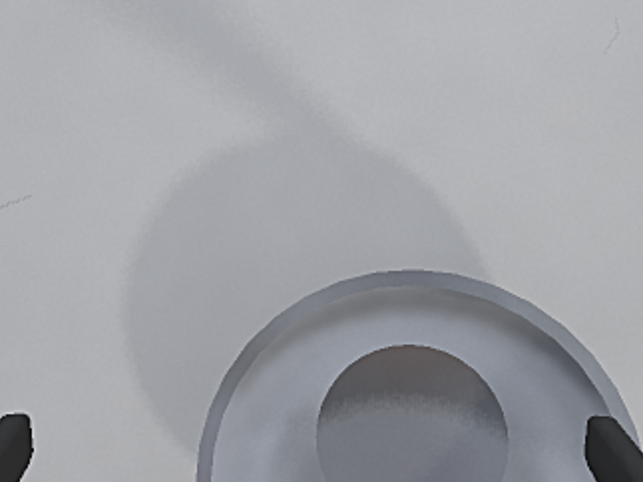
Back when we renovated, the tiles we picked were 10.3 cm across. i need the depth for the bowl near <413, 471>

16.7 cm

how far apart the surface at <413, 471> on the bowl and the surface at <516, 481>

2.3 cm

